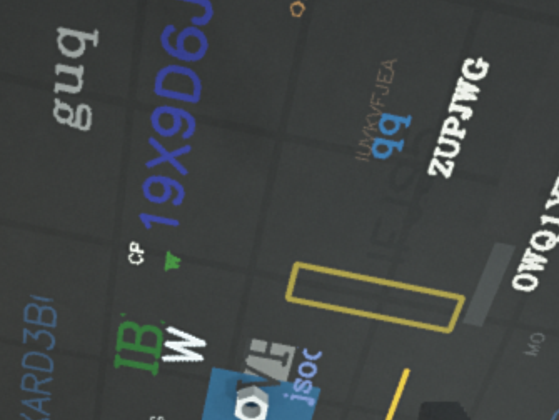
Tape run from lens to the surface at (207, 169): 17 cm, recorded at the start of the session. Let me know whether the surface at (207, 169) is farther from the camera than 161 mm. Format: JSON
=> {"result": true}
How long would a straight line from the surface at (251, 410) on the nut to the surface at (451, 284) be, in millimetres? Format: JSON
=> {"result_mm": 106}
